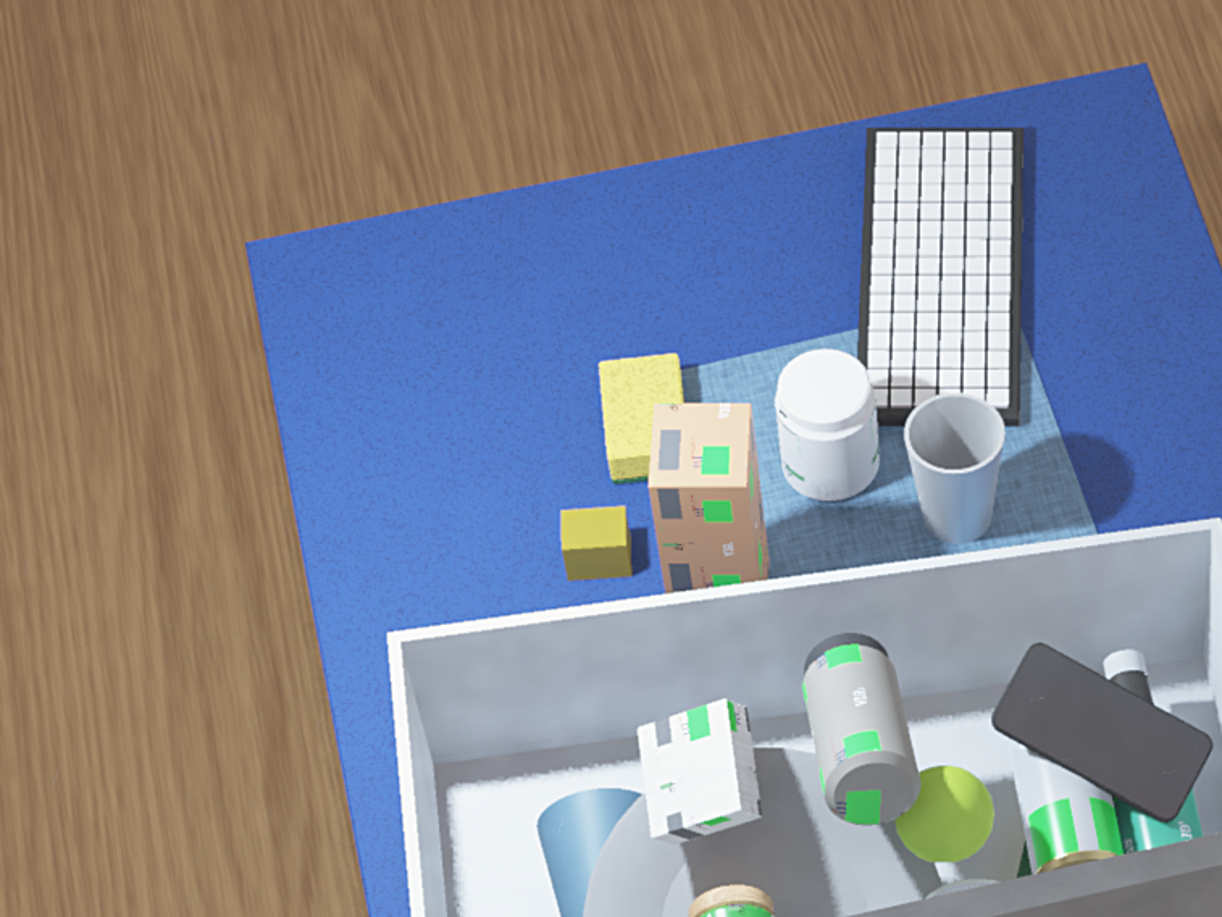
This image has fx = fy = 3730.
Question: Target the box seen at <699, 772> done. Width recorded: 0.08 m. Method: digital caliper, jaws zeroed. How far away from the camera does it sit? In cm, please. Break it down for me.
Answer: Actual span = 8.0 cm (your figure)
Opposite edges: (645, 779), (754, 764)
Apparent span = √((754 - 645)² + (779 - 764)²) = 110 px
Distance from the camera = focal length × actual span / apparent span = 3730 × 8.0 / 110 = 271.3 cm
